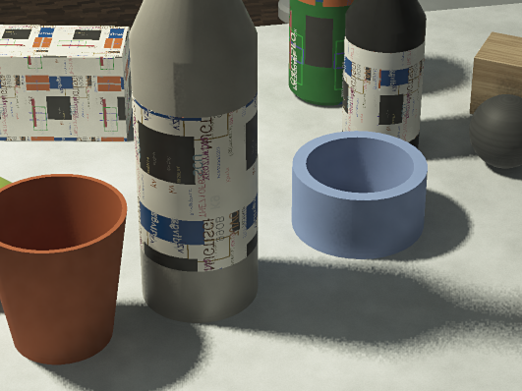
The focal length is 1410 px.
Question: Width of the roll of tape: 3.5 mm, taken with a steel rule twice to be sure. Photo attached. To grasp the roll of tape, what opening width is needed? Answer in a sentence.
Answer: I think there's been a mix-up: it looks like 92 mm, not 3.5 mm.

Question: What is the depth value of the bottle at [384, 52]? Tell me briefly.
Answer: 1036 mm from the camera.

